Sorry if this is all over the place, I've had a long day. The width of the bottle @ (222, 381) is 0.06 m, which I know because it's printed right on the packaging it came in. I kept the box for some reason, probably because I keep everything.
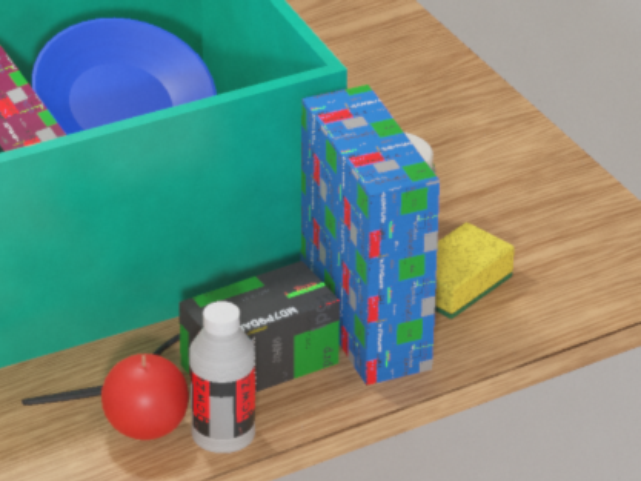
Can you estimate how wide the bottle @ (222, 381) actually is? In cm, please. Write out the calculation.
Physical size = 6.0 cm (from the question)
There's nothing to calculate: the width is 6.0 cm.
